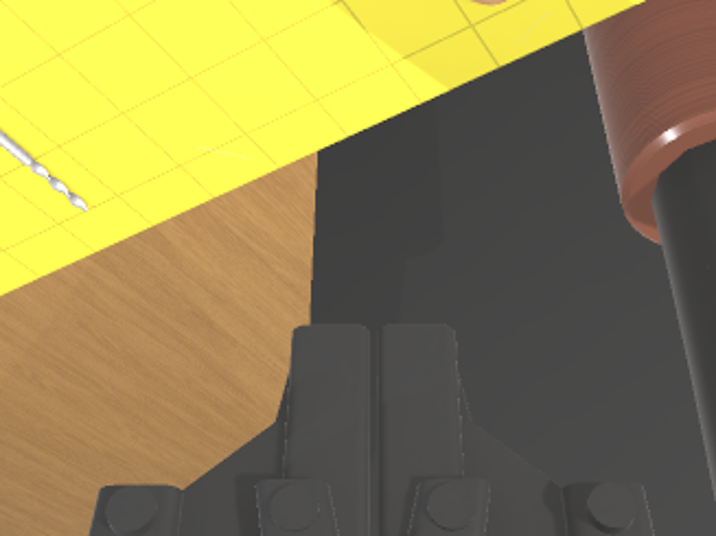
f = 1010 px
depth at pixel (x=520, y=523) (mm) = 97
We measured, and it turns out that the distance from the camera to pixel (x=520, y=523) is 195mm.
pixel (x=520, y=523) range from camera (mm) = 195
